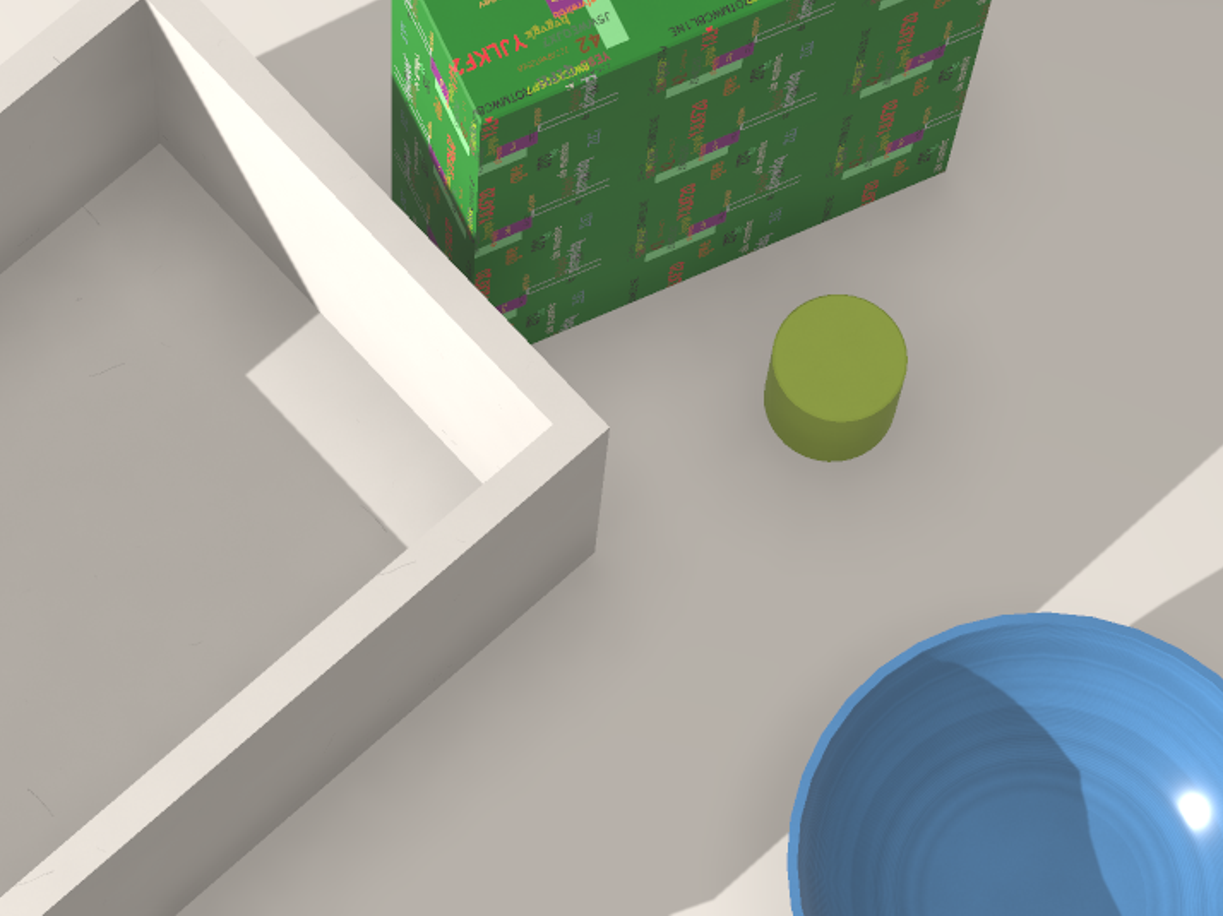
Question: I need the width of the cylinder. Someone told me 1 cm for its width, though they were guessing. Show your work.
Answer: Depth ≈ 160.5 cm
Edge pixels: (769, 361), (900, 394)
Size in pixels = √((900 - 769)² + (394 - 361)²) = 135 px
Focal length ≈ 5340 px
Real size = depth × size in pixels / focal length = 160.5 × 135 / 5340 = 4.1 cm
